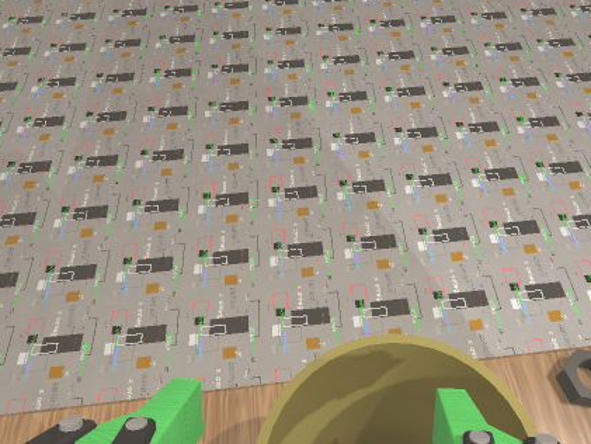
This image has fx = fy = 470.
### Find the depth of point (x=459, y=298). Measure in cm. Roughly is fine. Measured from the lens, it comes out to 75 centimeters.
75 centimeters

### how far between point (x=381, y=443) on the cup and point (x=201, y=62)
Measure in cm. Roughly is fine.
roughly 116 centimeters

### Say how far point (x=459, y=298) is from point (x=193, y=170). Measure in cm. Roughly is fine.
roughly 58 centimeters

